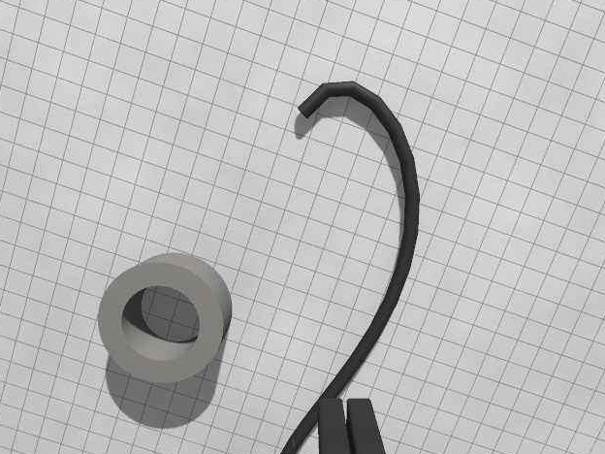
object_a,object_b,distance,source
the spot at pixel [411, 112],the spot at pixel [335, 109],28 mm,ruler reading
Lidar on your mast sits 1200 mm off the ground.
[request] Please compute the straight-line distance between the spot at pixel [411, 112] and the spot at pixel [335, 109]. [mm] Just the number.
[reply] 28
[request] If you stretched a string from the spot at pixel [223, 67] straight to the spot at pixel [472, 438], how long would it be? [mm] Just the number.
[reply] 178
